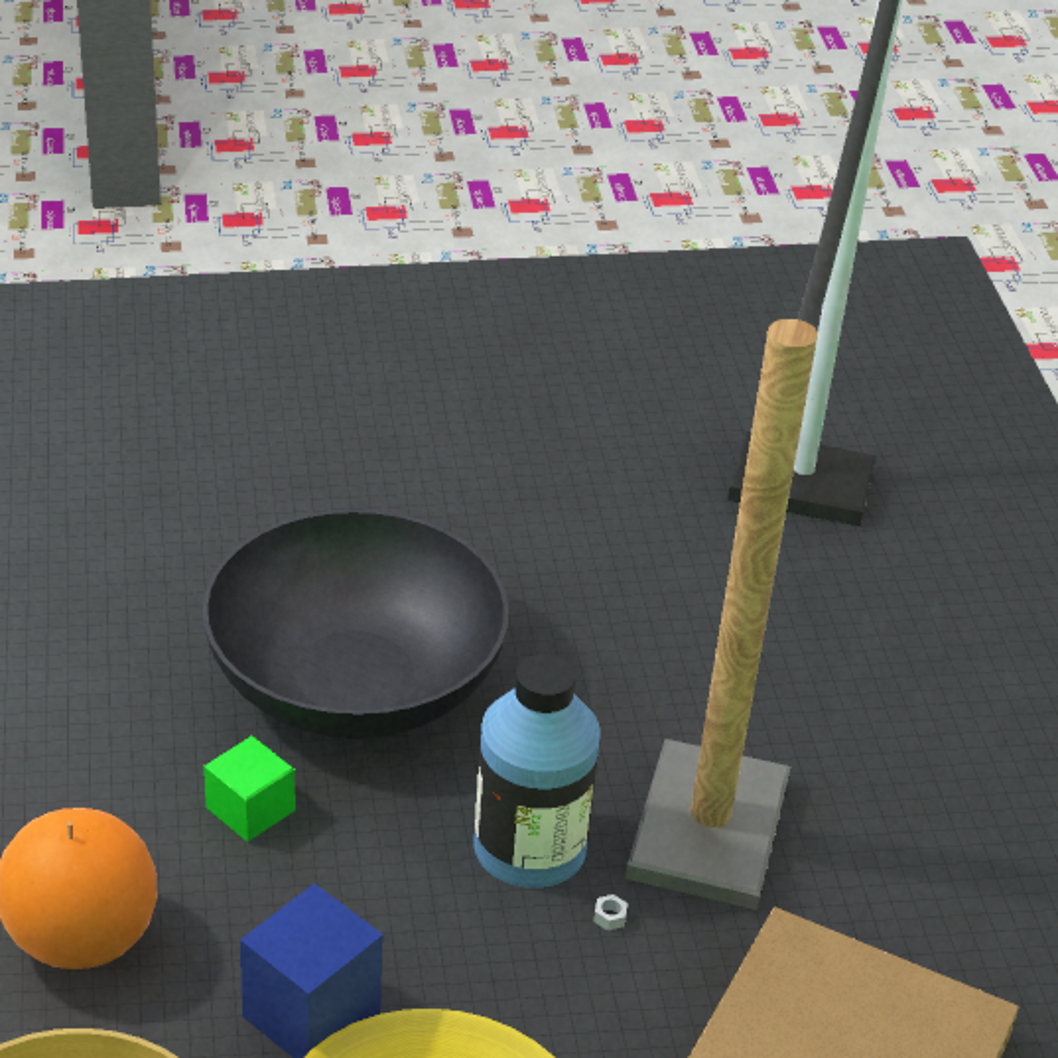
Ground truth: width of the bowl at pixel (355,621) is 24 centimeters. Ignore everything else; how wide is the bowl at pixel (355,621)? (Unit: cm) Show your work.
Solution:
Real size = 24.0 cm (as stated)
So the width is 24.0 cm.
